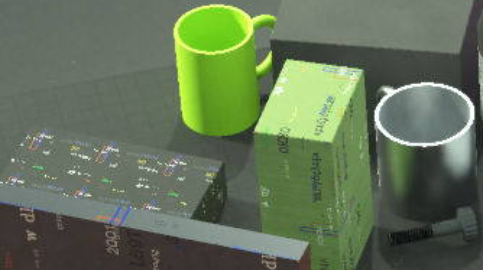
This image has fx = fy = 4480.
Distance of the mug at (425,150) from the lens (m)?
3.74
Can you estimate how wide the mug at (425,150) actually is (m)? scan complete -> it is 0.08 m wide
0.08
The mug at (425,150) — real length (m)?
0.12
